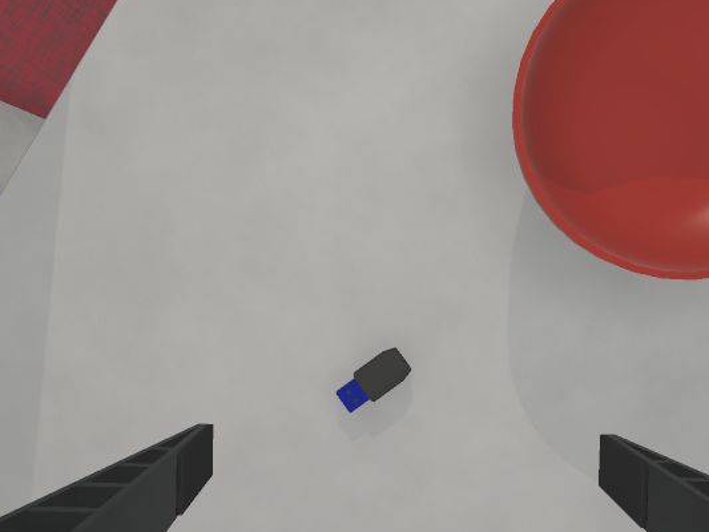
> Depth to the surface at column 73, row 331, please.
262 mm
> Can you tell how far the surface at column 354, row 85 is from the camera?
249 mm
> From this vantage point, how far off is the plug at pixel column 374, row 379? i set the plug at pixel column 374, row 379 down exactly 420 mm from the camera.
420 mm
